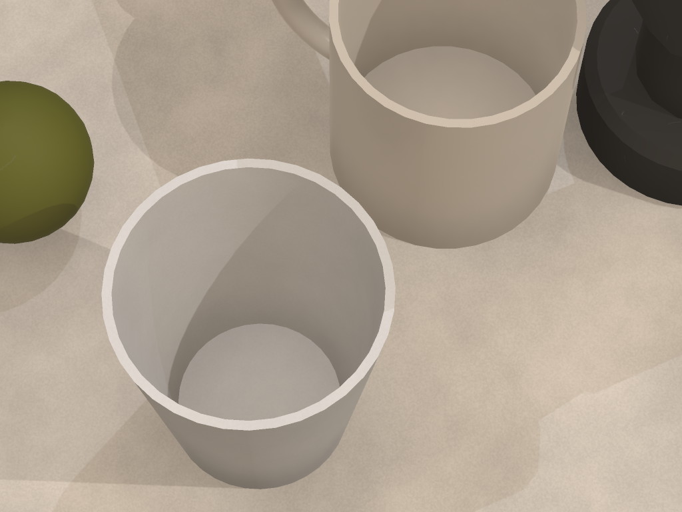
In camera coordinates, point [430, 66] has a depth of 76.3 cm.
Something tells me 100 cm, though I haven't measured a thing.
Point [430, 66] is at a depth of 76.3 cm.
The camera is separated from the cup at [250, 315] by 71.7 cm.
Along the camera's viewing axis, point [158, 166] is 75.1 cm out.
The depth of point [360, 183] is 72 cm.
